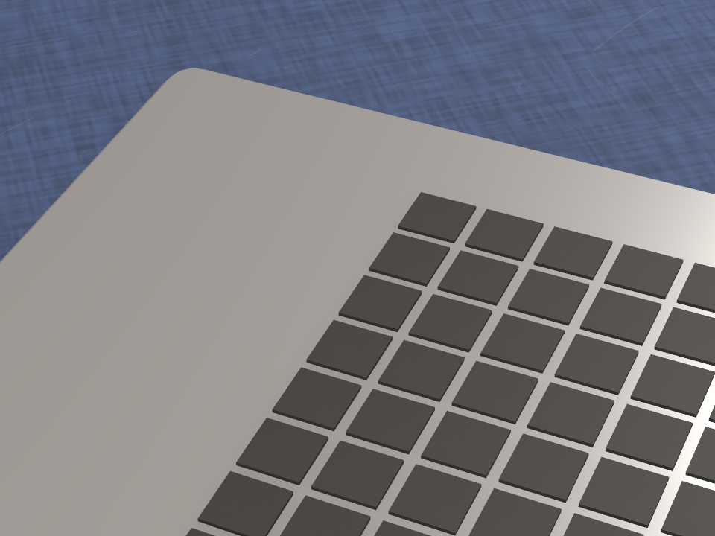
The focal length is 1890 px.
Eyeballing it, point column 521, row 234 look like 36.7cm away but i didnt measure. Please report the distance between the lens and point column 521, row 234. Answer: 49.6cm.
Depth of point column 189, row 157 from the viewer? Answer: 52.5cm.
